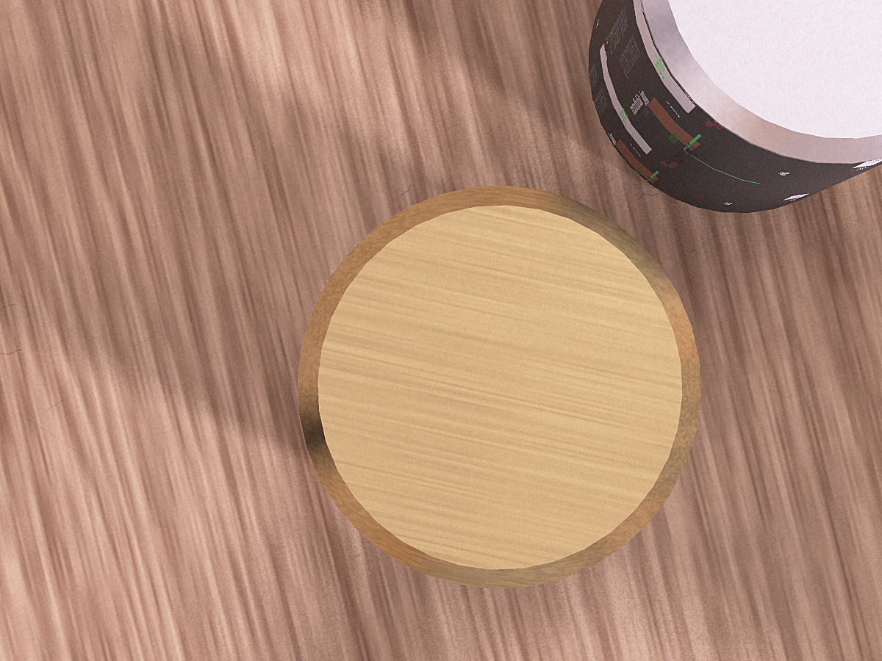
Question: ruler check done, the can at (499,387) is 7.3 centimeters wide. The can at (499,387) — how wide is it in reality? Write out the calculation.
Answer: True size ~ 7.3 cm, as given
There's nothing to calculate: the width is 7.3 cm.
